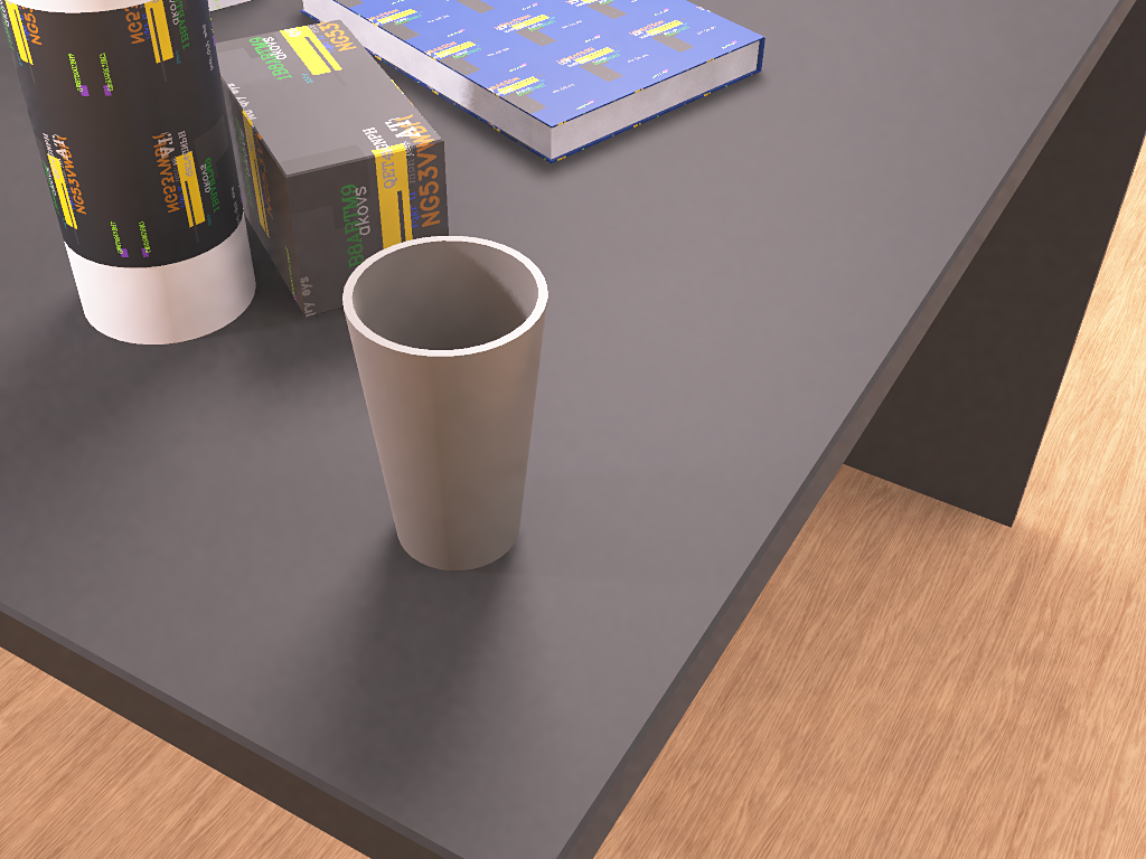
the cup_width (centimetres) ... 5.6
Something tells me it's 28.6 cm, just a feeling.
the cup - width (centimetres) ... 5.6
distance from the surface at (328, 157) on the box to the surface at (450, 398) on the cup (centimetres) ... 18.4
